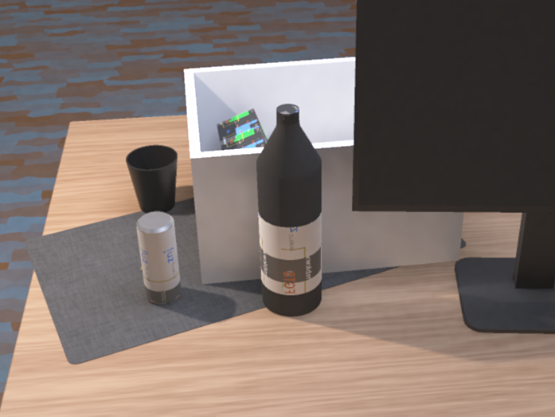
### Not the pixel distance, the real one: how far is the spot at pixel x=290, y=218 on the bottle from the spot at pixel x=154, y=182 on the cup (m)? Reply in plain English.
Straight-line distance, the spot at pixel x=290, y=218 on the bottle to the spot at pixel x=154, y=182 on the cup: 0.363 m.

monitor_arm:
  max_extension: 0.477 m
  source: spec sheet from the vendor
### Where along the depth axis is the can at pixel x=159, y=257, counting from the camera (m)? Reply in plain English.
The range from the camera to the can at pixel x=159, y=257 is 1.282 m.

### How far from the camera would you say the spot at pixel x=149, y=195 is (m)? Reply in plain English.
The spot at pixel x=149, y=195 is at a depth of 1.51 m.

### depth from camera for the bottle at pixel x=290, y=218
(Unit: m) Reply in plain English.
The camera sees the bottle at pixel x=290, y=218 at a depth of 1.208 m.

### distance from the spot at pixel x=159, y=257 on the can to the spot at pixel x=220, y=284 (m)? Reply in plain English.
Going straight from the spot at pixel x=159, y=257 on the can to the spot at pixel x=220, y=284 covers 0.128 m.

